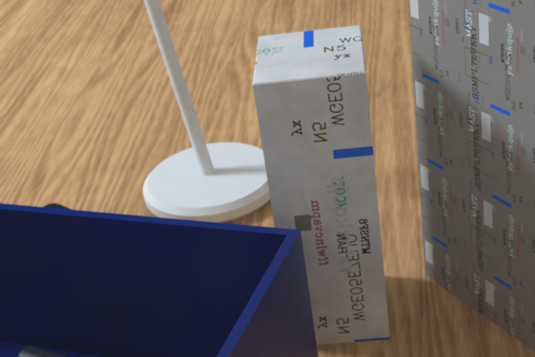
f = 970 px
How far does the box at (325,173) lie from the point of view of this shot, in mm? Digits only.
584

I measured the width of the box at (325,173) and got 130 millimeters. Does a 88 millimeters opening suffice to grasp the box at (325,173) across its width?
No.

